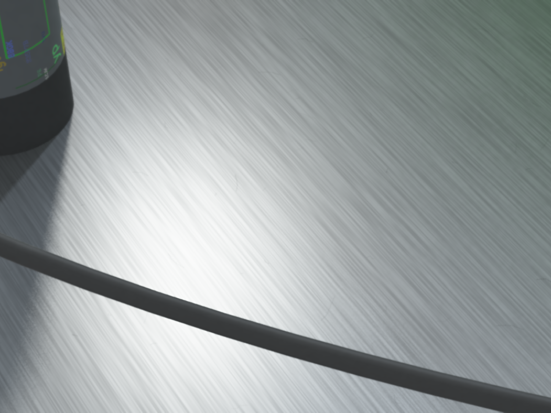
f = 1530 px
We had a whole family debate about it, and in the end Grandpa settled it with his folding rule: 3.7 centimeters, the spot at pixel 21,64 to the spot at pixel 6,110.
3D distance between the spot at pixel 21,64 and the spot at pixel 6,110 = 3.7 centimeters
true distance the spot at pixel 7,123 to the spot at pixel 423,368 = 54.7 centimeters
